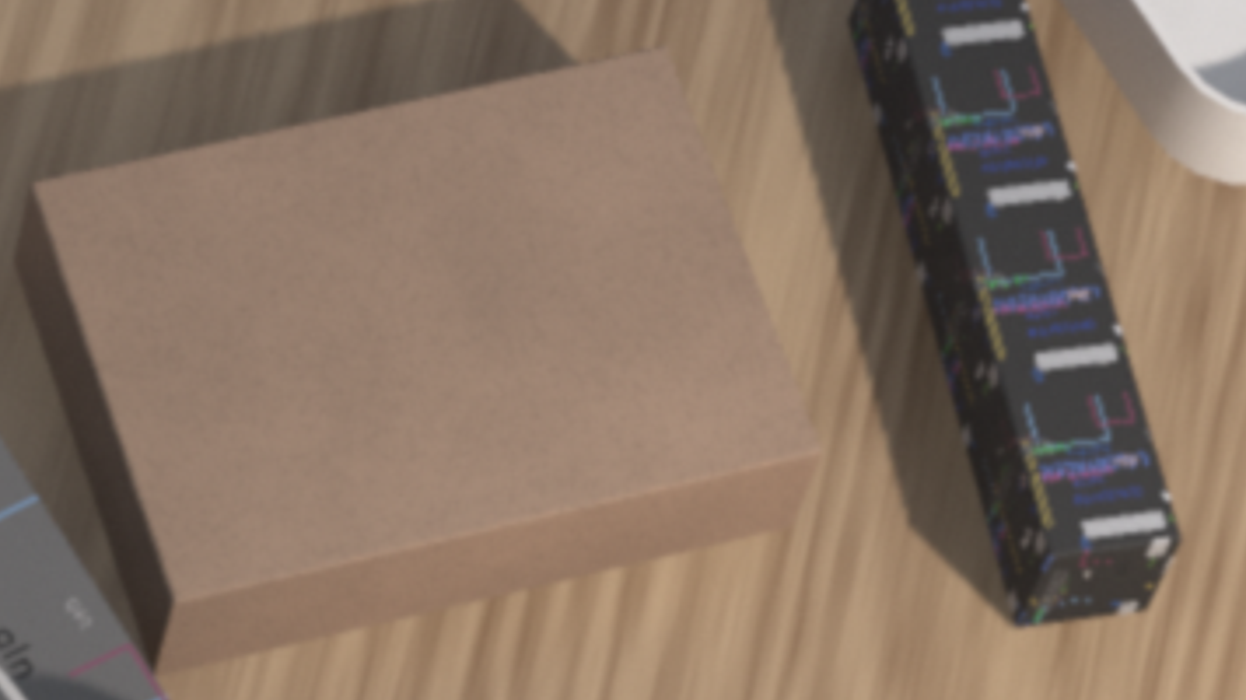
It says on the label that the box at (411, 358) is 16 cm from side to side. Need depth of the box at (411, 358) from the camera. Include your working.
Actual span: about 16.0 cm (from the question)
Edges: (76, 433), (754, 274)
Apparent span = sqrt((754 - 76)^2 + (433 - 274)^2) = 696 px
Focal length: about 7980 px
Depth = focal length * actual span / apparent span = 7980 * 16.0 / 696 = 183.4 cm
